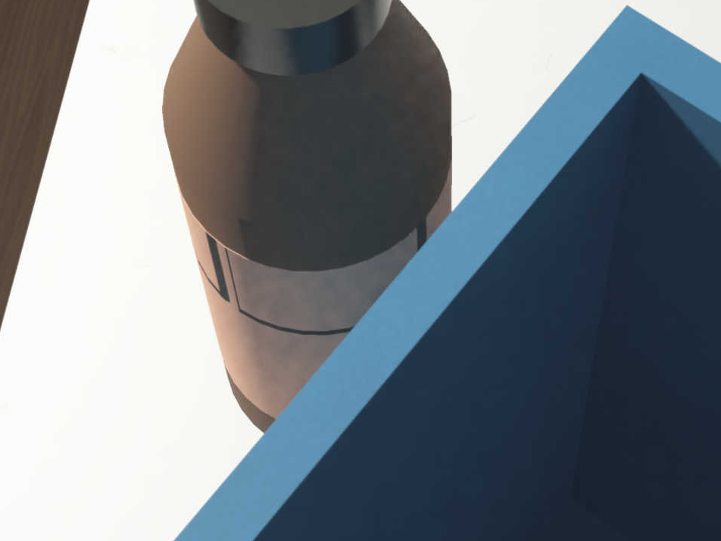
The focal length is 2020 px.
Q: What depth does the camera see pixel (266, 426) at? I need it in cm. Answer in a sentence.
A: The distance from the camera to pixel (266, 426) is 41.6 cm.
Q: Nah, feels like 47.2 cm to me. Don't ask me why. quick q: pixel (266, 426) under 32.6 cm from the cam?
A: no
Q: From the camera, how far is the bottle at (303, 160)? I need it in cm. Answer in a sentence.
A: The range from the camera to the bottle at (303, 160) is 31.3 cm.
